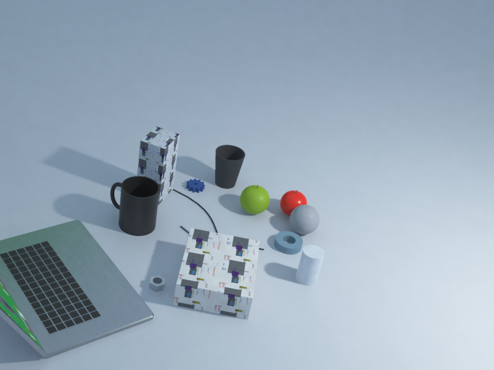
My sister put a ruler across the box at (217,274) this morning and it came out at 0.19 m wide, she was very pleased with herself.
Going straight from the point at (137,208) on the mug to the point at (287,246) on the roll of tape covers 0.44 m.
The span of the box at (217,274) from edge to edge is 0.19 m.
